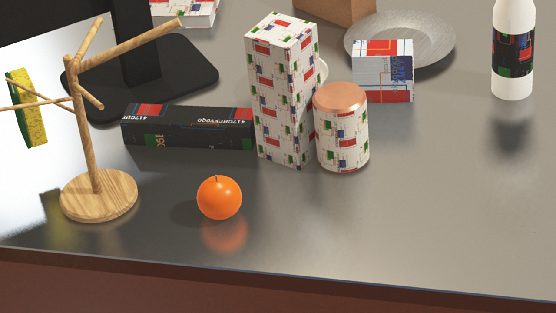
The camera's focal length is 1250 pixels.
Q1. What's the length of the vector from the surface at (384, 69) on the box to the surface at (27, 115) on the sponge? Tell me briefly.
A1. It's about 0.52 metres.

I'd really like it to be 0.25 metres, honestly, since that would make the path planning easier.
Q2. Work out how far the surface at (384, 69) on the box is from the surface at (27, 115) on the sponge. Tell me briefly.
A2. I get 0.52 metres.

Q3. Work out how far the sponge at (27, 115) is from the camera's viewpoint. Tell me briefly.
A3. Depth: 1.74 metres.

